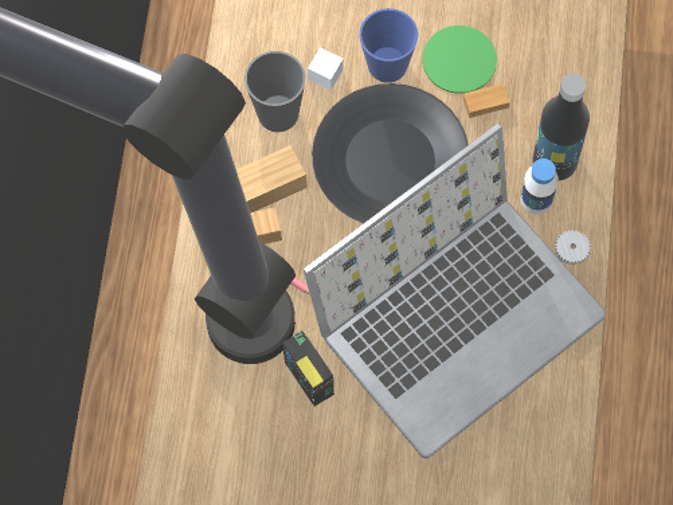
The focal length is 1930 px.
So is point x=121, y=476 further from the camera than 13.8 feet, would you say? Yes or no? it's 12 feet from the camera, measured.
No.
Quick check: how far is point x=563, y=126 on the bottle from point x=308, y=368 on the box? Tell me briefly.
1.6 feet
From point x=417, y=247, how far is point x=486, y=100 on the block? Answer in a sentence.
I get 0.9 feet.
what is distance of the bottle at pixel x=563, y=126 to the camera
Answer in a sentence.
That's 8.9 feet.
